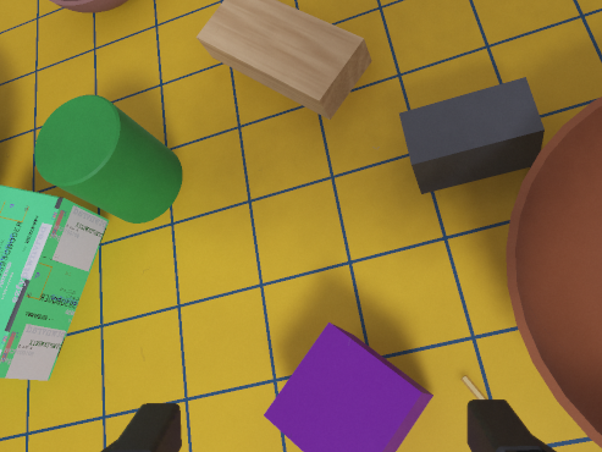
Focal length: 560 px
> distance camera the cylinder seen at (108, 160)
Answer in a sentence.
The range from the camera to the cylinder seen at (108, 160) is 25.3 centimetres.
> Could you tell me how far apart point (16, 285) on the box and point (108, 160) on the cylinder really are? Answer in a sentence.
From point (16, 285) on the box to point (108, 160) on the cylinder it is 7.9 centimetres.
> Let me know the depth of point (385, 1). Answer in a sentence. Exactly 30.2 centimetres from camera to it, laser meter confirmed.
The depth at point (385, 1) is 30.2 centimetres.
